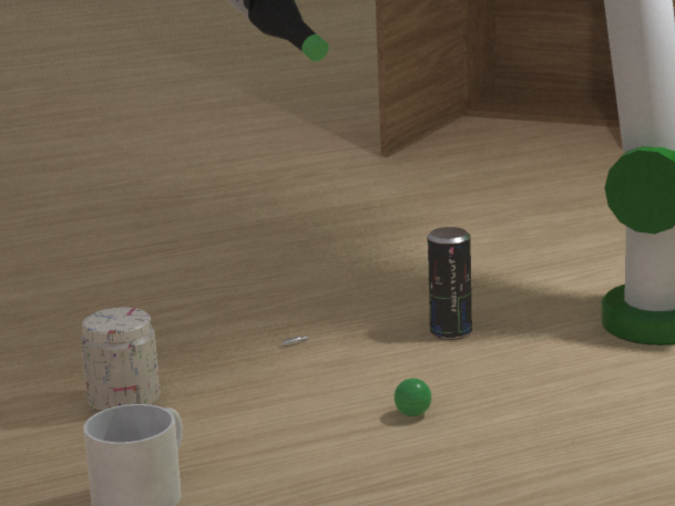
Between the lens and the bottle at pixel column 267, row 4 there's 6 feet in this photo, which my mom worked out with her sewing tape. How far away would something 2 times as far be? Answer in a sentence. That comes to 12 feet.
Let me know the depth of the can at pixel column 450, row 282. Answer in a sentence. That's 5.7 feet.
